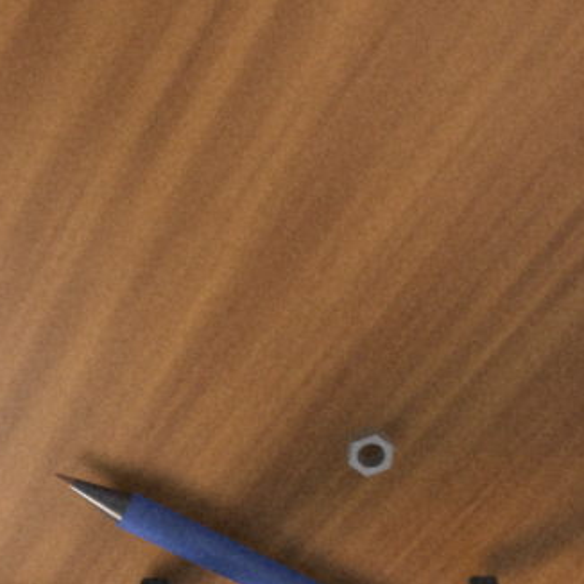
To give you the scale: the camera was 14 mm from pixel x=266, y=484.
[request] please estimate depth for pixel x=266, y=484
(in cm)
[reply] It looks closer to 14 centimeters, so I'd double-check that 14 mm.
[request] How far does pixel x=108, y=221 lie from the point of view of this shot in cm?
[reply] It's roughly 12.5 centimeters from the lens.
